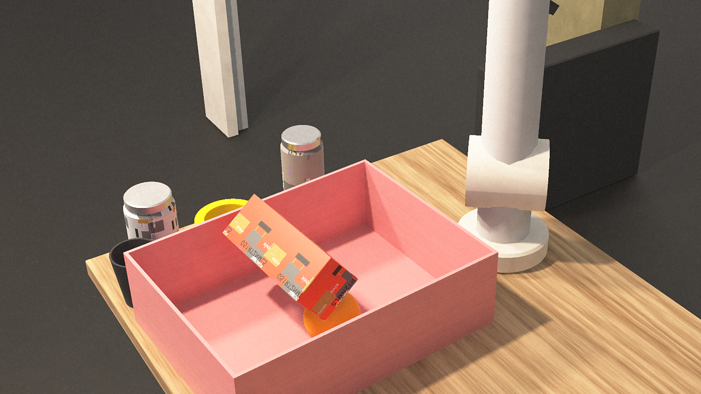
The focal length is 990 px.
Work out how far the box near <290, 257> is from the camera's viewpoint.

Approximately 4.2 feet.

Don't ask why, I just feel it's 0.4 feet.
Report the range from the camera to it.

Approximately 4.2 feet.

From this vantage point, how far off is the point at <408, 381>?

Approximately 4.2 feet.

